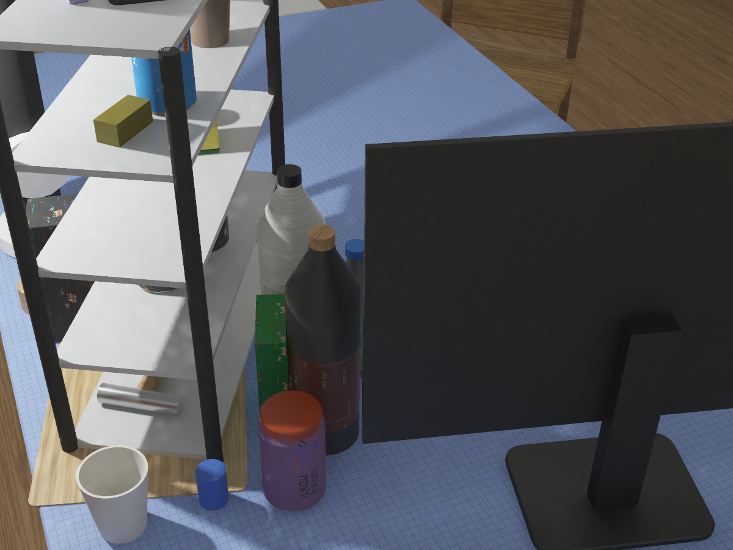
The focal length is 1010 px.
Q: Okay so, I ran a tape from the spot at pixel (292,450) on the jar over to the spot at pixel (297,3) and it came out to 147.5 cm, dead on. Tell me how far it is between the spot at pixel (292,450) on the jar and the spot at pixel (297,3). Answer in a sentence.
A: It's 147.5 cm, as stated.
